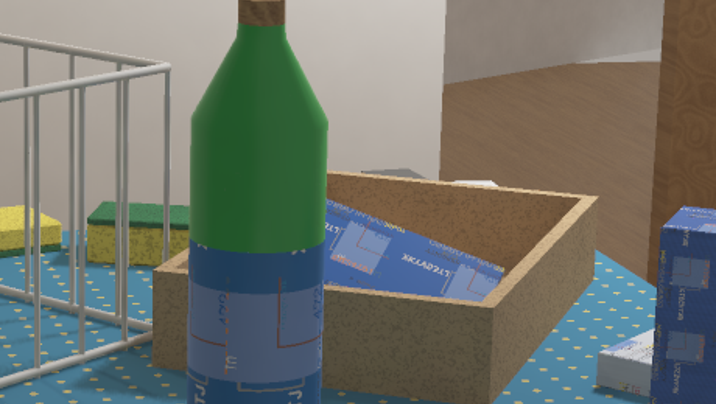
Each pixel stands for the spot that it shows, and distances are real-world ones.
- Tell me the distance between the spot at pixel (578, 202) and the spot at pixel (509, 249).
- Around 8 centimeters
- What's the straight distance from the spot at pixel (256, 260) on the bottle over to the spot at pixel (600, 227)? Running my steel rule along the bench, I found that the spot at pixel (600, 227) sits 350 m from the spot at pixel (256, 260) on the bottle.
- 350 m can't be right. It looks like about 354 centimeters.
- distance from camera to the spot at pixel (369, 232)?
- Around 178 centimeters
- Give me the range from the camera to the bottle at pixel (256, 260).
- Around 148 centimeters
